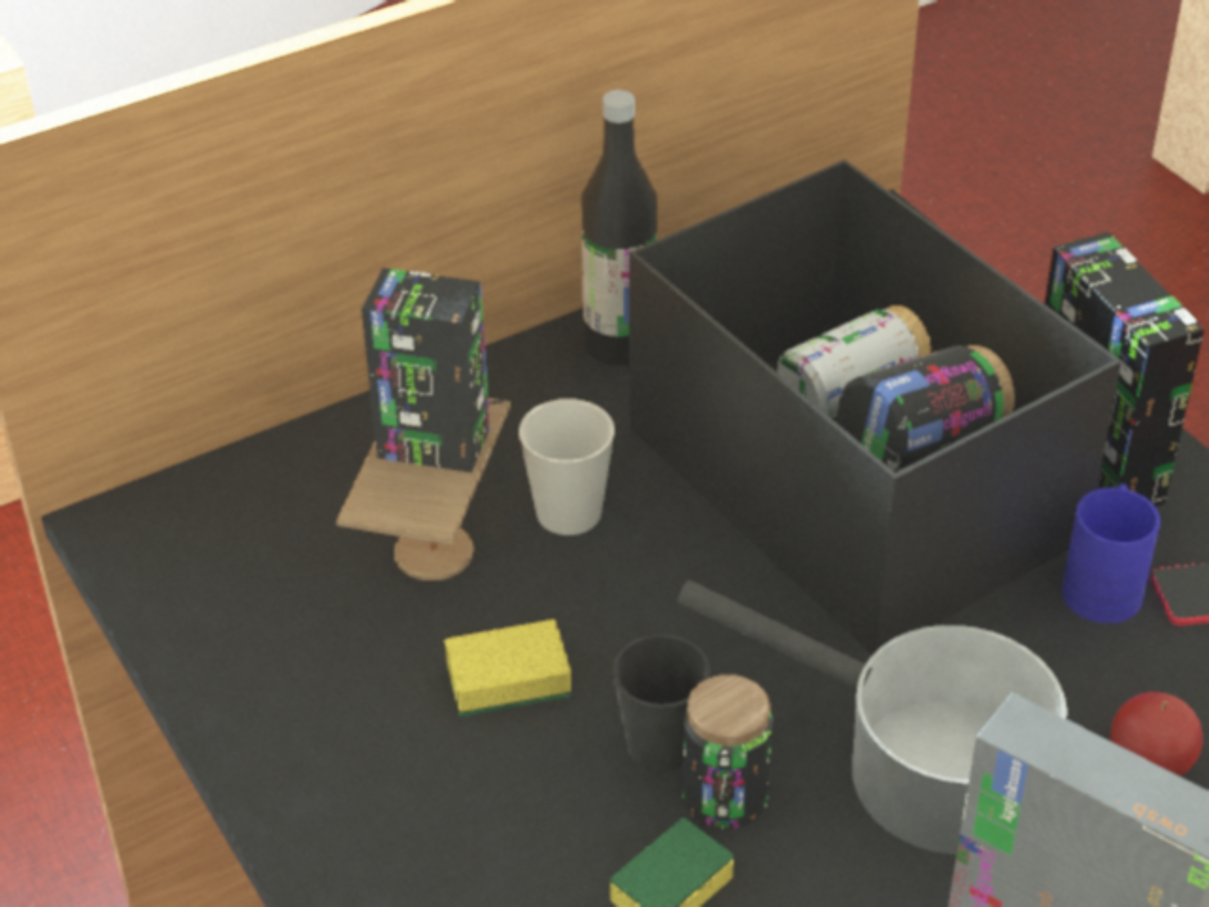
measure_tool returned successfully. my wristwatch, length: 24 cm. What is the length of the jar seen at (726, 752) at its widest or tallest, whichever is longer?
Around 13 cm.
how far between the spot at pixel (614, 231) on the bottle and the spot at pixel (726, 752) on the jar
Around 61 cm.
